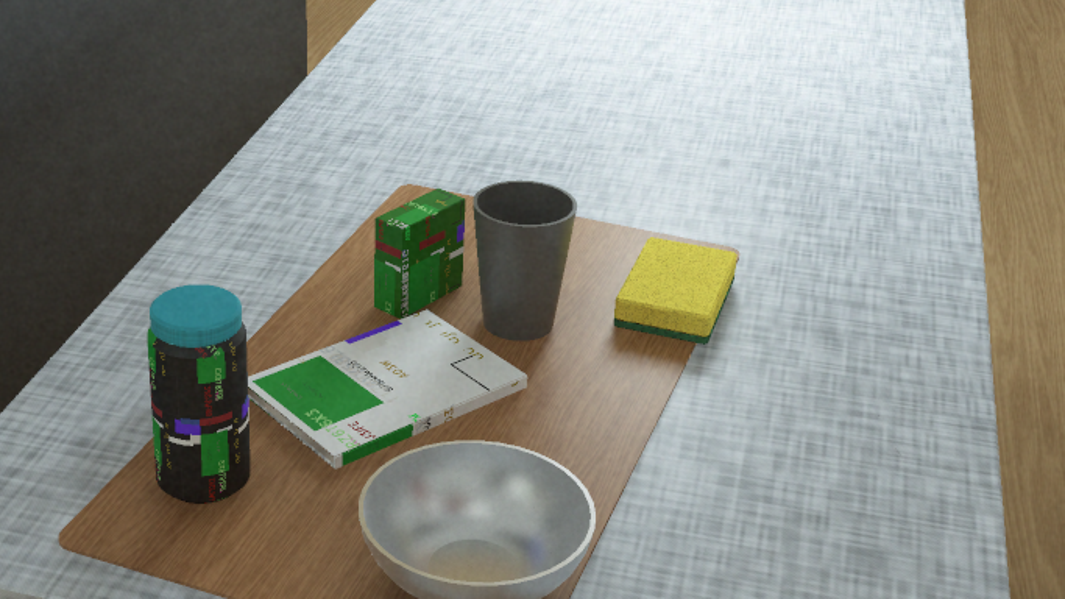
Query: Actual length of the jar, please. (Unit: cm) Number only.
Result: 14.2
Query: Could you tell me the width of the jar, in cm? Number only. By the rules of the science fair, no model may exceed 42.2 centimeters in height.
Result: 6
